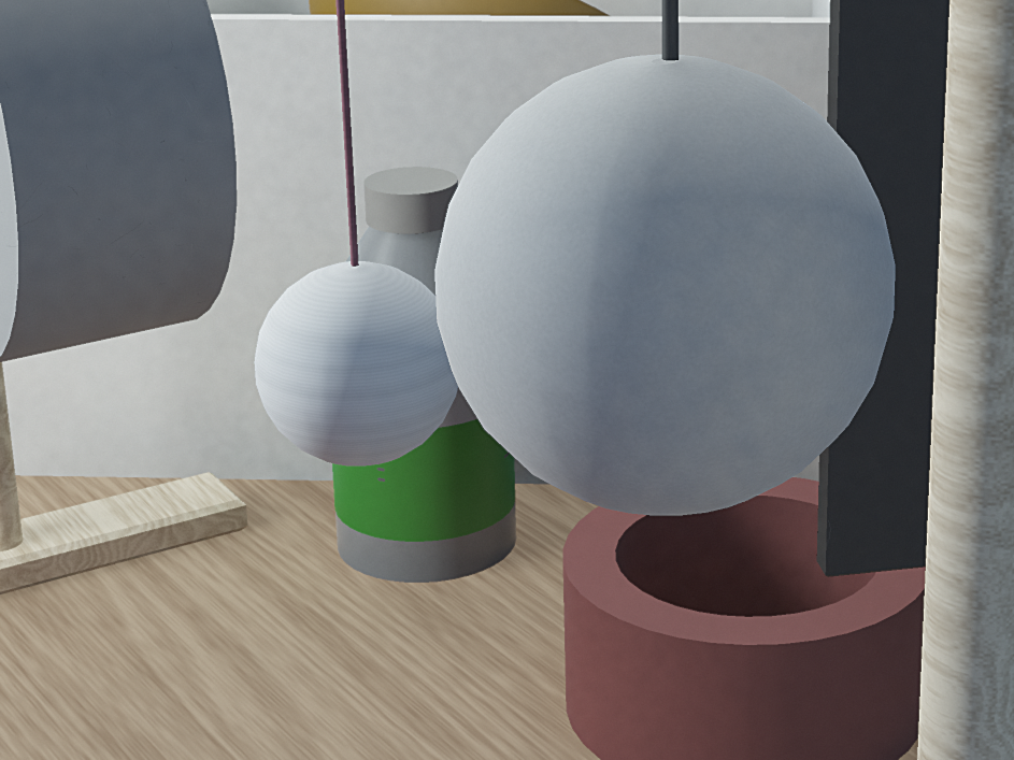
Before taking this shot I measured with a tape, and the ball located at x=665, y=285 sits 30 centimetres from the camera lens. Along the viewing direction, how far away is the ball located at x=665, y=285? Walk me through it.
Depth ≈ 30.0 cm (from the question)
No estimate is needed, so the answer is 30.0 cm.
